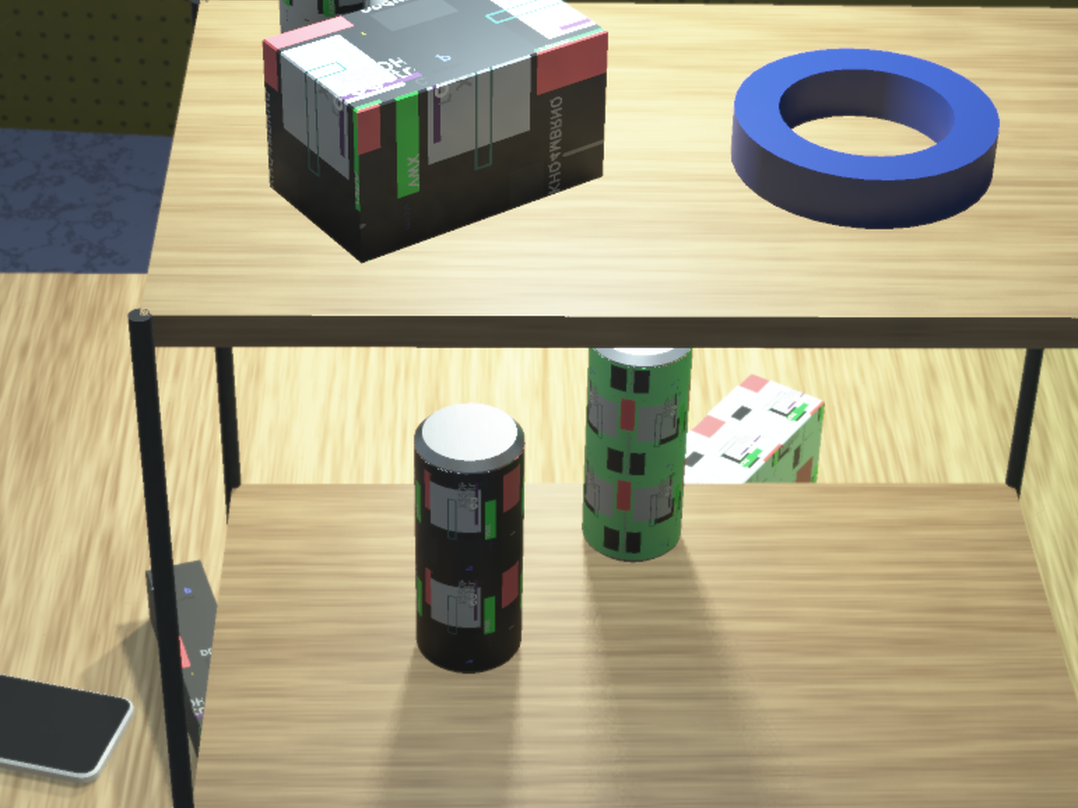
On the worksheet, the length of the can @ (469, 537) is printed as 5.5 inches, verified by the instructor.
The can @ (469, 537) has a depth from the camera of 47 inches.
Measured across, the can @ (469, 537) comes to 2 inches.
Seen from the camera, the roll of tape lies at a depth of 40.8 inches.
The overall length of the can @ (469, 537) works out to 5.5 inches.
